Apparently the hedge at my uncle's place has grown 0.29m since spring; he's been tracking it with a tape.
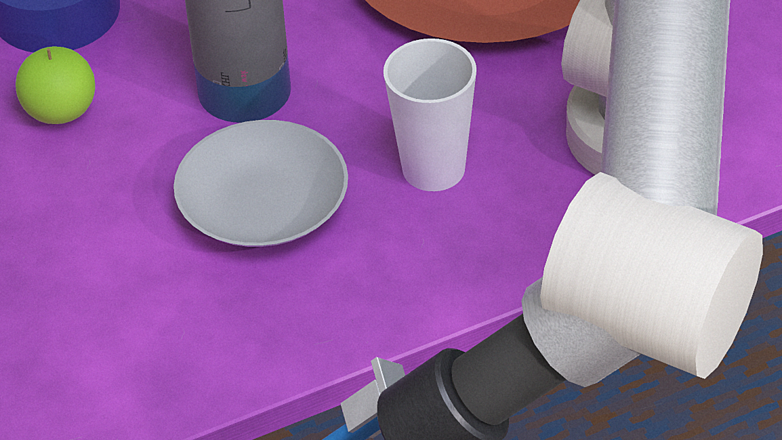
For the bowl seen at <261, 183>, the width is 0.13m.
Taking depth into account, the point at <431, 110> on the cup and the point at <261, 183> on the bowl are 0.17m apart.
